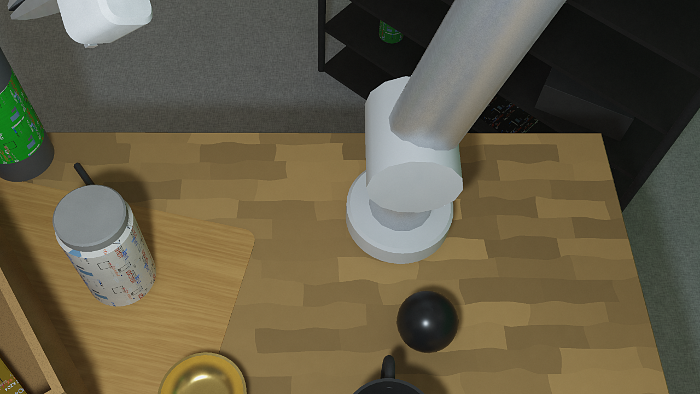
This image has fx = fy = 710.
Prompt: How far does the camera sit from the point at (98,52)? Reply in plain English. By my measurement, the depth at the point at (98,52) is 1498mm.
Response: The depth of the point at (98,52) is 1498mm.

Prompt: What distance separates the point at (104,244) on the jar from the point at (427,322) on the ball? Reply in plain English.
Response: The point at (104,244) on the jar and the point at (427,322) on the ball are 257mm apart.

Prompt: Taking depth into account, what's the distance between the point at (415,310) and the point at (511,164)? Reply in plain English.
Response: The 3D distance between the point at (415,310) and the point at (511,164) comes to 215mm.

